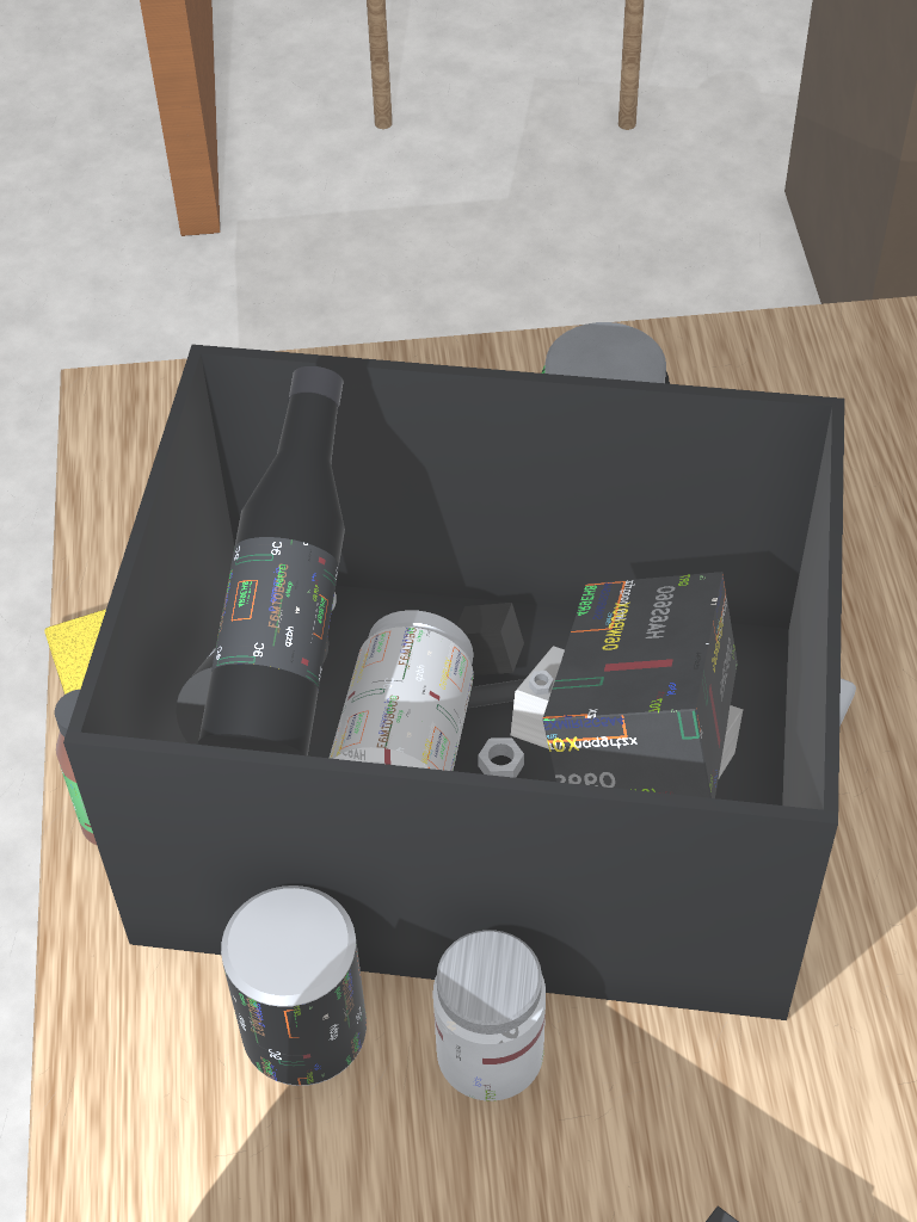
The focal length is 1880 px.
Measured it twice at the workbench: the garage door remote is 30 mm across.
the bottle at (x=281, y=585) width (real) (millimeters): 59
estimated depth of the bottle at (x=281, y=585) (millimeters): 1029
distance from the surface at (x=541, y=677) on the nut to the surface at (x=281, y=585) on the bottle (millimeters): 192
